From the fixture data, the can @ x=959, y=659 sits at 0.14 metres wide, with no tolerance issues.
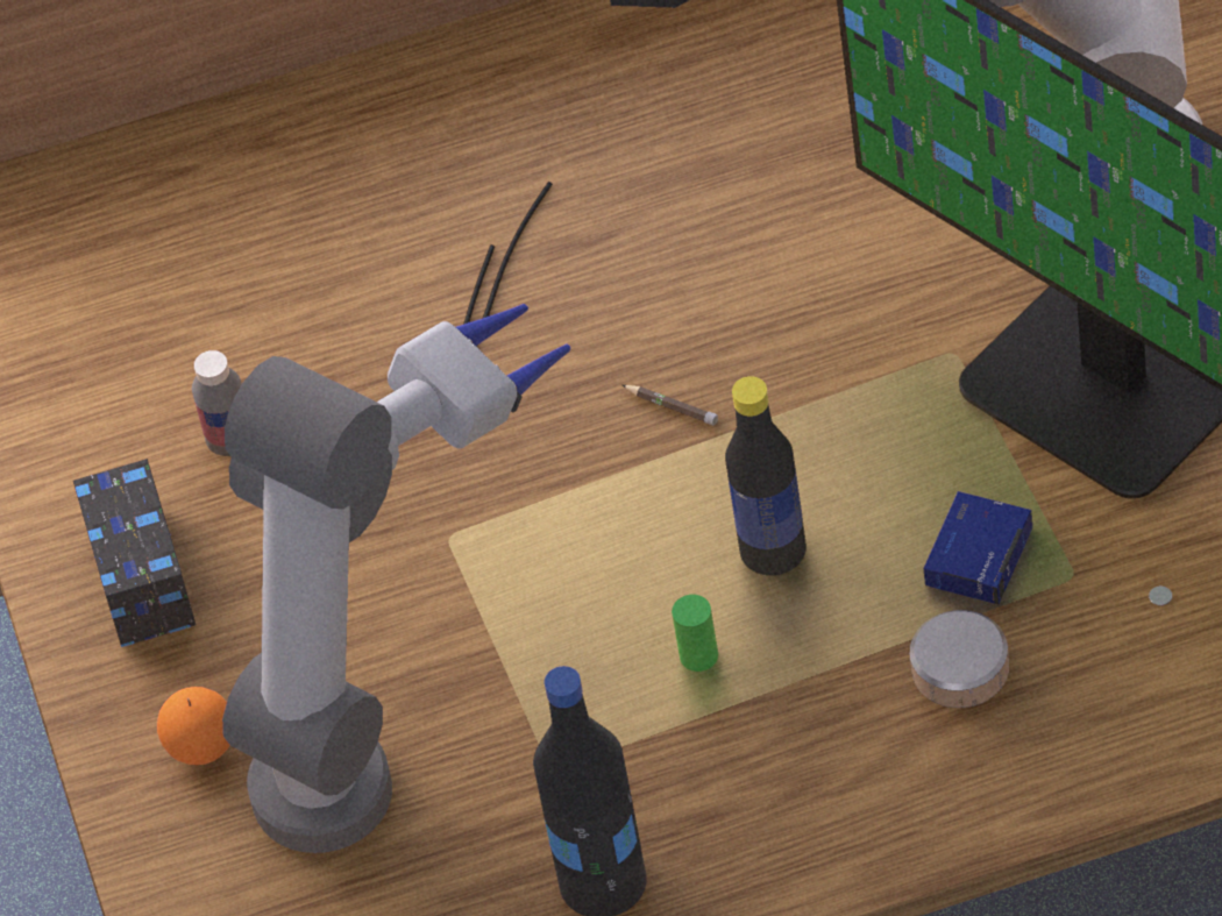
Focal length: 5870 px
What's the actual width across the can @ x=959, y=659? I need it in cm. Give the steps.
True span ≈ 14.0 cm (your figure)
Answer: 14.0 cm
